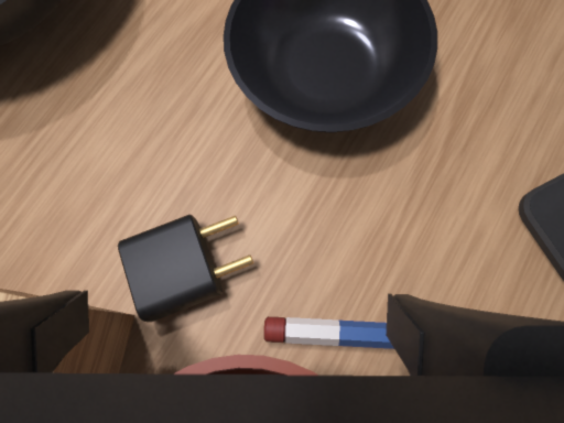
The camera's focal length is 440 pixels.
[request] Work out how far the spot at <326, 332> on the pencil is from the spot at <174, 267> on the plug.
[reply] 7 centimeters.
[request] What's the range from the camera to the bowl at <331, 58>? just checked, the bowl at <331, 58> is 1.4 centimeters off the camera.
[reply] 1.4 centimeters can't be right. It looks like about 22 centimeters.
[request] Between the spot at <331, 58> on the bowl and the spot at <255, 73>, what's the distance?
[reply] 4 centimeters.
